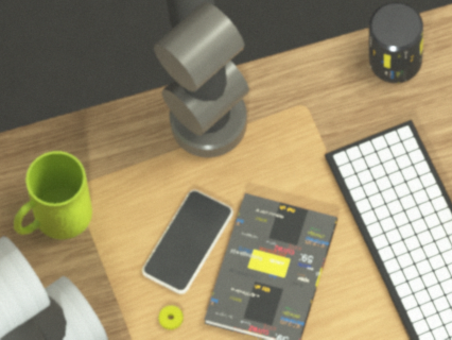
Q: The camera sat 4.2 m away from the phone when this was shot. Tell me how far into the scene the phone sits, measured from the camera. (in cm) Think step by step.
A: Distance ≈ 420.0 cm (your figure)
No estimate is needed, so the answer is 420.0 cm.
